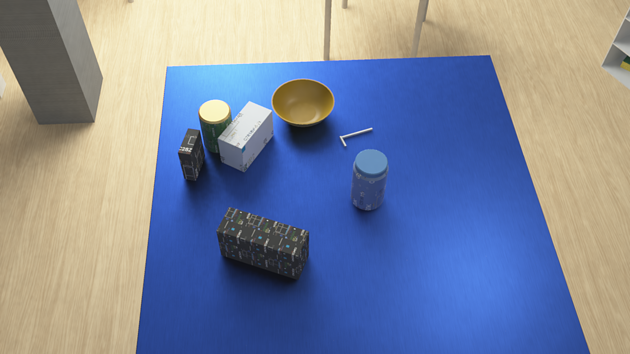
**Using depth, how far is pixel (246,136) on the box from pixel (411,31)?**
As the crow flies, pixel (246,136) on the box to pixel (411,31) is 1.79m.

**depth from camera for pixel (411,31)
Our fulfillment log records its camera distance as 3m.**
Pixel (411,31) is at a depth of 3m.

